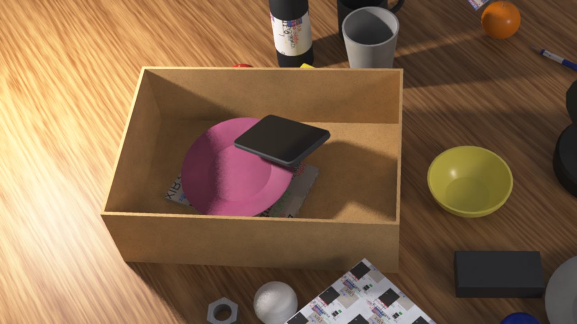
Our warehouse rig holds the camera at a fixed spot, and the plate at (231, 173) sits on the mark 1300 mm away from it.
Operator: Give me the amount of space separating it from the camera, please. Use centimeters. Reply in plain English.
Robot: The camera is 130 centimetres from the plate at (231, 173).
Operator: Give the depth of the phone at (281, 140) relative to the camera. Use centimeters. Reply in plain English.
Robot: 122 centimetres from the camera.
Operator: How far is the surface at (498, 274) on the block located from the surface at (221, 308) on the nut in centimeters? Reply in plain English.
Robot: Straight line: 40 centimetres.
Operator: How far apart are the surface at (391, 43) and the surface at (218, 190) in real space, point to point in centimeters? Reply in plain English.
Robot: It comes to 37 centimetres.
